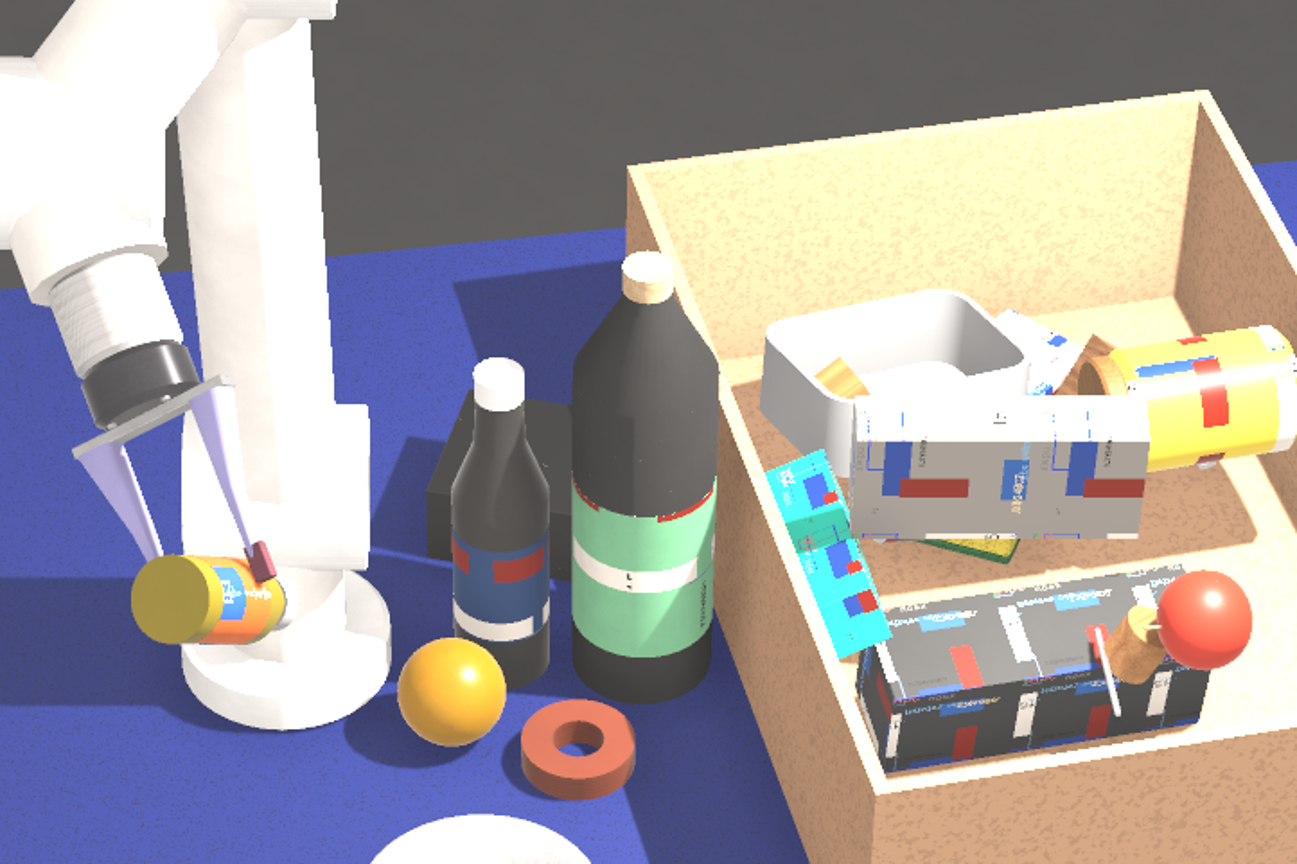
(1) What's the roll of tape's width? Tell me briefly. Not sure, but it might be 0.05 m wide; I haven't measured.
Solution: The roll of tape: about 0.07 m.
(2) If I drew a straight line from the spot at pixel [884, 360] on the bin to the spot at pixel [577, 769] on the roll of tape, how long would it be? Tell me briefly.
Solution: That's roughly 0.42 m.
